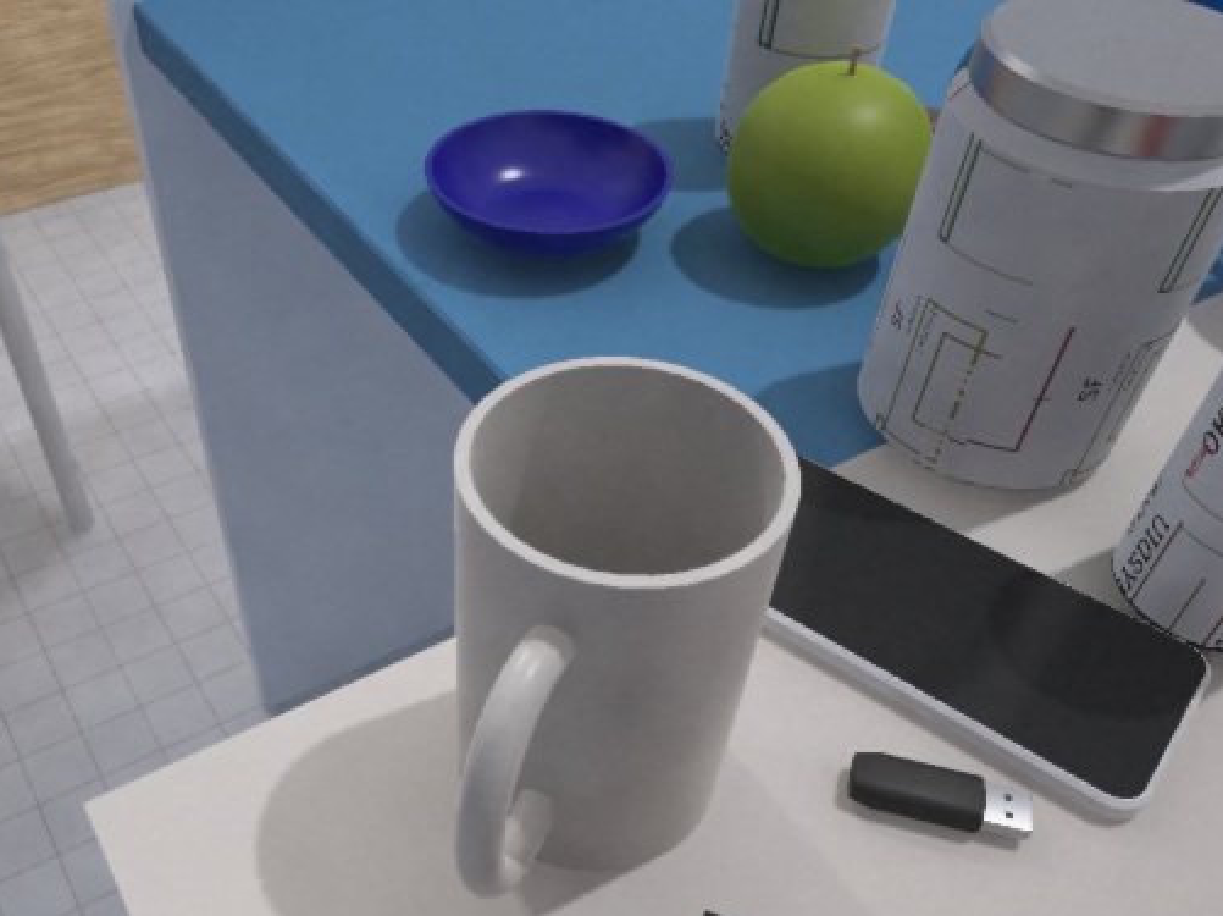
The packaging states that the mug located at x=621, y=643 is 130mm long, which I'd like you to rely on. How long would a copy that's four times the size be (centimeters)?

It works out to 52 centimeters.

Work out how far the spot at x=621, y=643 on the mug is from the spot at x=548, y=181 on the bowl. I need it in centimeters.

Straight line: 36.7 centimeters.

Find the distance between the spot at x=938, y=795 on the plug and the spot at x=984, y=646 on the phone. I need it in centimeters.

6 centimeters

